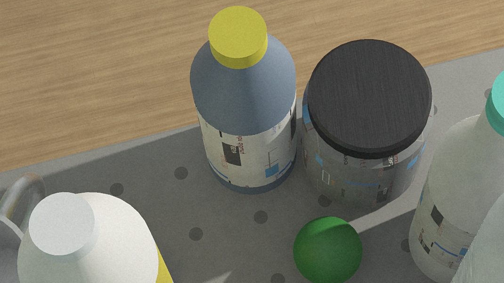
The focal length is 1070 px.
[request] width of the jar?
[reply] approximately 75 mm
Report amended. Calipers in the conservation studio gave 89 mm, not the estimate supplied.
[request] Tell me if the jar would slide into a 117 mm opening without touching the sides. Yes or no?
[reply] yes
